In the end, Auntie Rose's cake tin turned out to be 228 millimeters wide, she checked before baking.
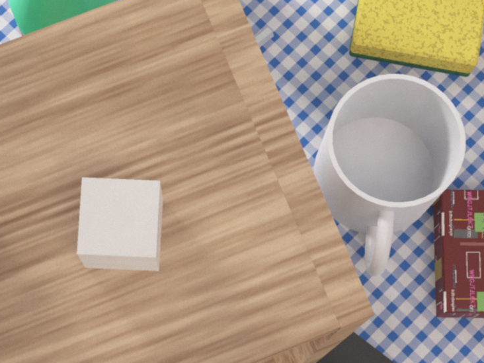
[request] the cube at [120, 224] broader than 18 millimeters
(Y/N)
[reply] Y
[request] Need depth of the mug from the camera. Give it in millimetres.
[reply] 724
